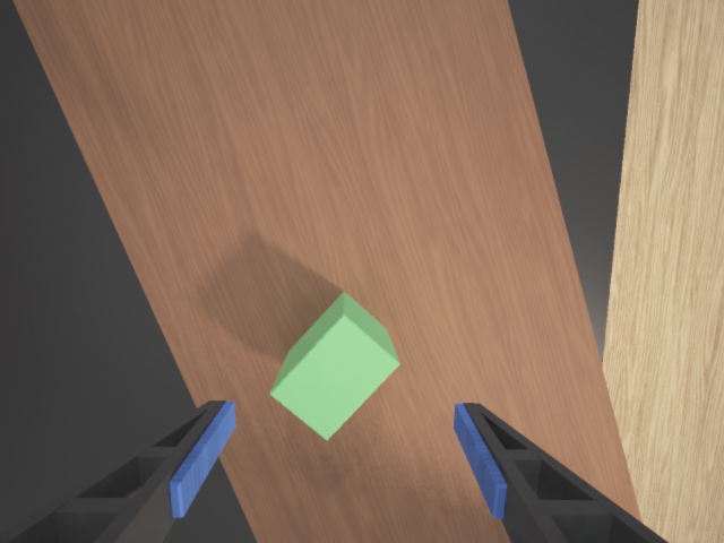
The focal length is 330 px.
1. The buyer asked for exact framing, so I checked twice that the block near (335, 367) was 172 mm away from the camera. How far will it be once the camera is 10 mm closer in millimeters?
That would be 162 mm.
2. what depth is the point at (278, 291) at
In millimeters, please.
229 mm.
